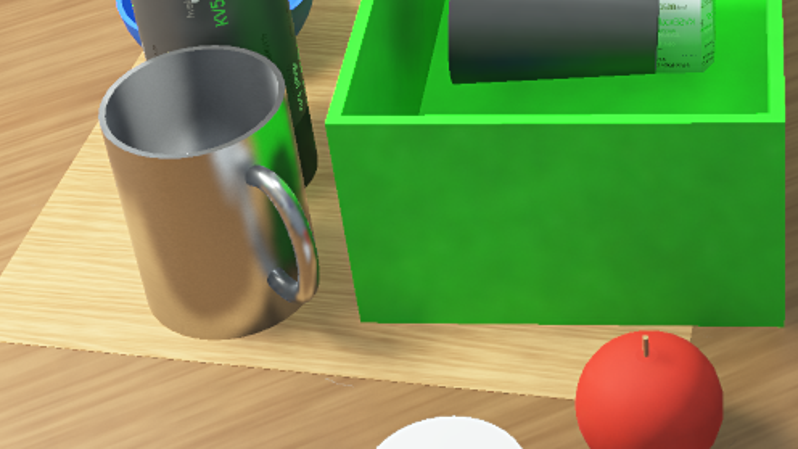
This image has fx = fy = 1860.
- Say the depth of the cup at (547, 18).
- The cup at (547, 18) sits 91.9 cm from the camera.
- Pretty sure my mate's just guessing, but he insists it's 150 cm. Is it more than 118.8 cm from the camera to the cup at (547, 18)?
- No
